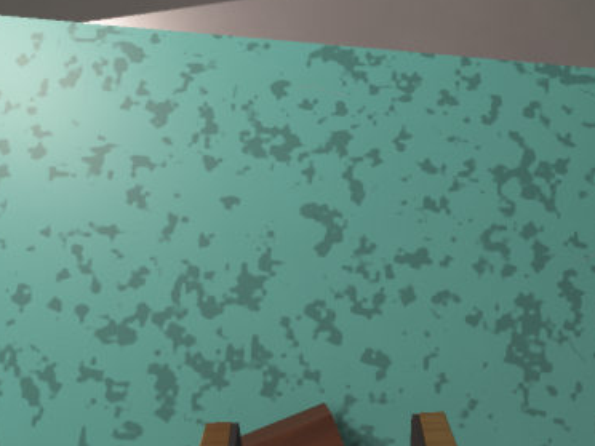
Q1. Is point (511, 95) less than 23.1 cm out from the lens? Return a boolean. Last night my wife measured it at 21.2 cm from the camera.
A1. True

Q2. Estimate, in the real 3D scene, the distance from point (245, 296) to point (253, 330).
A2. Approx. 1.1 cm.

